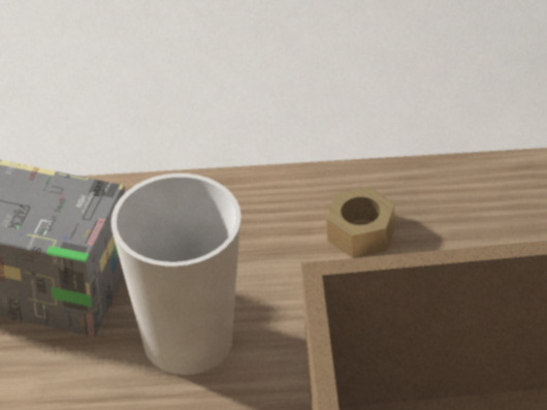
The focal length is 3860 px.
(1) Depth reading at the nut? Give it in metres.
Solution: 2.43m
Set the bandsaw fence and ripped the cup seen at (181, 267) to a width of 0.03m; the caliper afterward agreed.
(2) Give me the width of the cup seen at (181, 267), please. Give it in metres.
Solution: 0.03m
